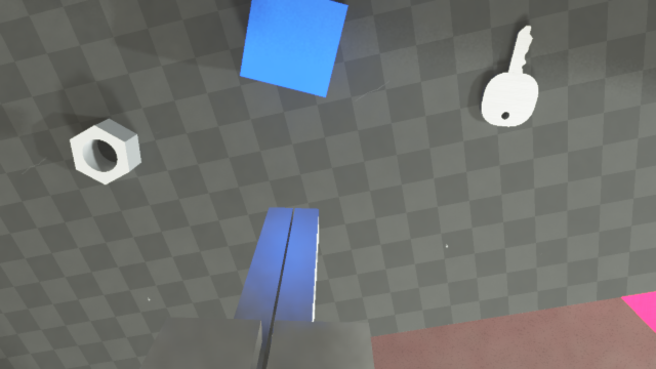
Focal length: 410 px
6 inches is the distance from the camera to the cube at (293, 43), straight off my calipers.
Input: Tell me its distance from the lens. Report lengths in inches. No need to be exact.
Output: 6 inches.
